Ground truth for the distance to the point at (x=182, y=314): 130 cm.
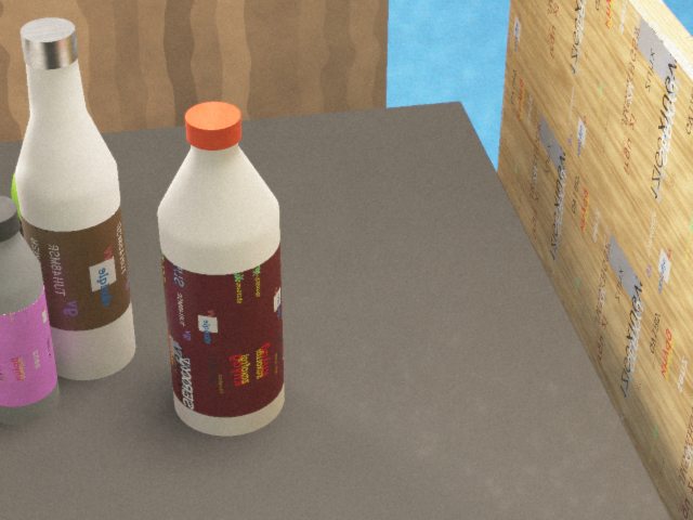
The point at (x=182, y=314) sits 130 cm from the camera.
